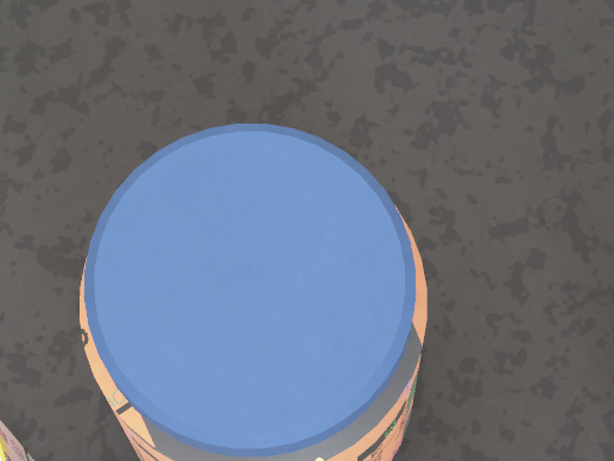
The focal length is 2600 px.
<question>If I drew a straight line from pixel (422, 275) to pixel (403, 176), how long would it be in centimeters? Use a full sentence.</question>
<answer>Measured in 3D, the distance from pixel (422, 275) to pixel (403, 176) is 10.3 centimetres.</answer>
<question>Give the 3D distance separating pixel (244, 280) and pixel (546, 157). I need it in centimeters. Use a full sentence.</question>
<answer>The straight-line distance between pixel (244, 280) and pixel (546, 157) is 14 centimetres.</answer>
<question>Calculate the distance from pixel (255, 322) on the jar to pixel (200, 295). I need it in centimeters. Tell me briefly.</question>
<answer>Straight-line distance, pixel (255, 322) on the jar to pixel (200, 295): 1.1 centimetres.</answer>
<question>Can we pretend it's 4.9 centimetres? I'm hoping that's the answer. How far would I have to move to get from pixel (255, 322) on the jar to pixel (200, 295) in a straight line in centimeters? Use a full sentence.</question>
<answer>Going straight from pixel (255, 322) on the jar to pixel (200, 295) covers 1.1 centimetres.</answer>
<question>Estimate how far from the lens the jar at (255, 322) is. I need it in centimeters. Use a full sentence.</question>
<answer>The range from the camera to the jar at (255, 322) is 46.2 centimetres.</answer>
